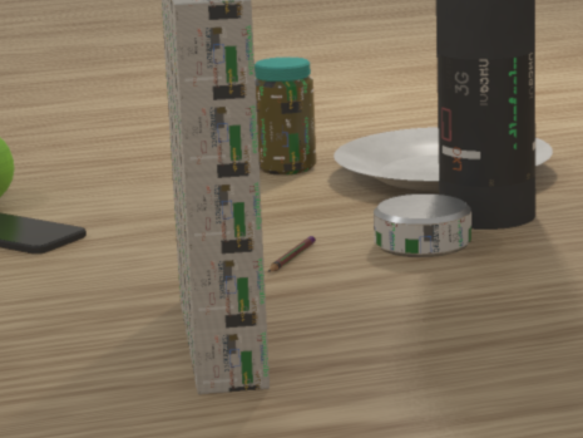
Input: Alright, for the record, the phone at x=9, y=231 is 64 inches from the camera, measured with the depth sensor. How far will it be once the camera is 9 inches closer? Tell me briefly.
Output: Going by the figure you gave, it's 55 inches.
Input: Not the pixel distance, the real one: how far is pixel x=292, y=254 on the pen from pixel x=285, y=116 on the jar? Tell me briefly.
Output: Straight line: 11.5 inches.
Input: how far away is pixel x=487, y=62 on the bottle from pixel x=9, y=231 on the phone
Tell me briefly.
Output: It comes to 18.3 inches.
